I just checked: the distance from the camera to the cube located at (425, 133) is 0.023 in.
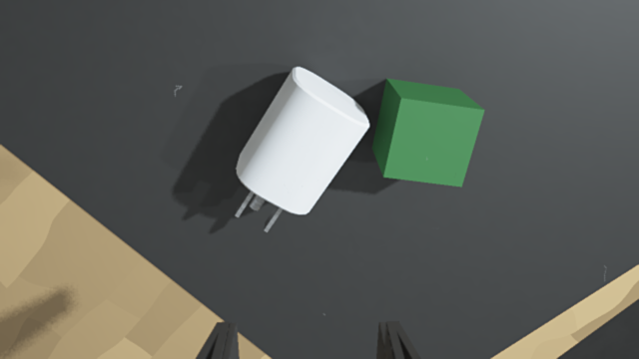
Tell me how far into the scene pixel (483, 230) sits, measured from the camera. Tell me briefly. Somewhere near 9 in.
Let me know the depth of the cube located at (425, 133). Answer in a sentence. I think there's been a mix-up: it looks like 6.9 in, not 0.023 in.
